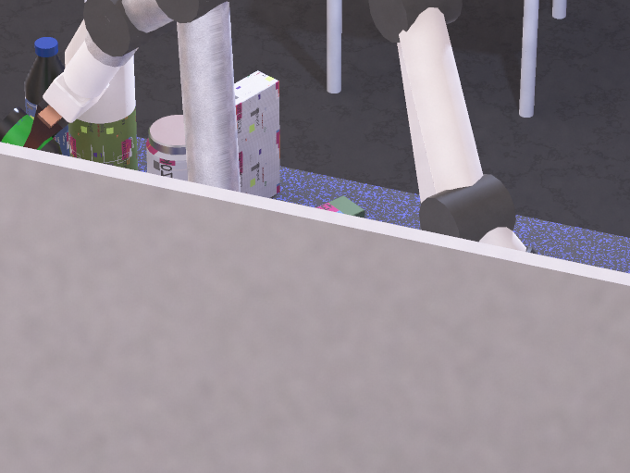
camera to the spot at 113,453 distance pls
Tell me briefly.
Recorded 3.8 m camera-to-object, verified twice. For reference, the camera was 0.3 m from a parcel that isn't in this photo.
Relative to the camera, the spot at 113,453 sits at a depth of 3.8 m.
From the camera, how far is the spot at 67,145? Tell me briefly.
Relative to the camera, the spot at 67,145 sits at a depth of 4.5 m.
